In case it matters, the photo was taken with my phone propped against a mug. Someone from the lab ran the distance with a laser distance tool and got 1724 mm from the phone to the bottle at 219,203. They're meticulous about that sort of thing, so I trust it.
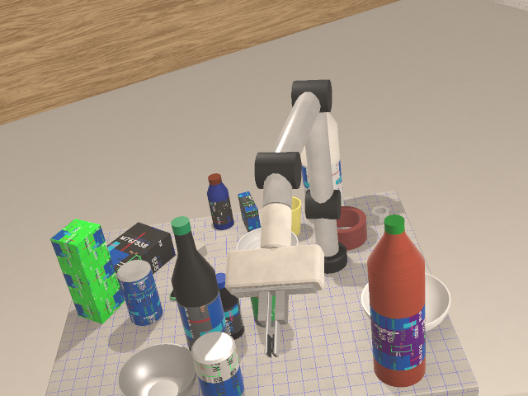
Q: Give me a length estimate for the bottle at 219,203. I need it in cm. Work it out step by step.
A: Depth ≈ 172.4 cm, as given
Opposite edges: (214, 173), (224, 229)
Apparent size = √((224 - 214)² + (229 - 173)²) = 57 px
Focal length ≈ 680 px
Actual size = depth × apparent size / focal length = 172.4 × 57 / 680 = 14.5 cm
